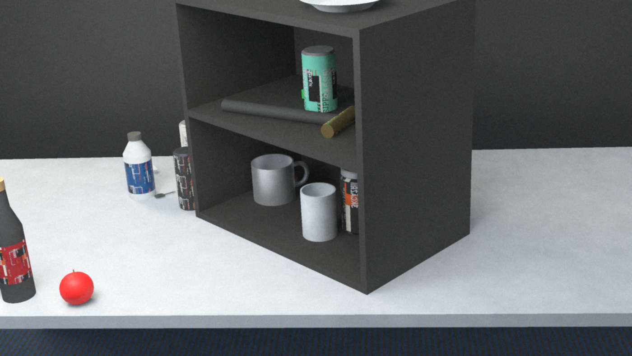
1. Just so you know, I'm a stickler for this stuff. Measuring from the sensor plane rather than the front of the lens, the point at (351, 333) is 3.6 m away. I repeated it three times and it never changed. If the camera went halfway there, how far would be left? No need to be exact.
1.8 m.
